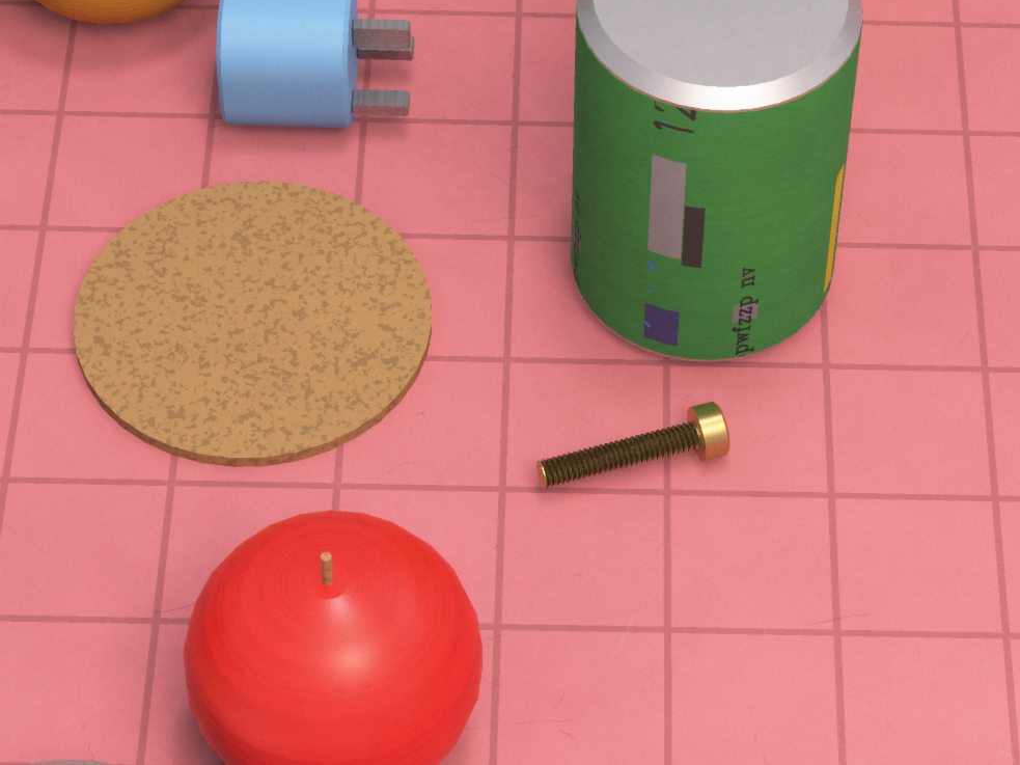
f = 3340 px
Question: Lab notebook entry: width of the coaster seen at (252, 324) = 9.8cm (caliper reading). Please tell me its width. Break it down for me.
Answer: Actual span = 9.8 cm (given)
Answer: 9.8 cm
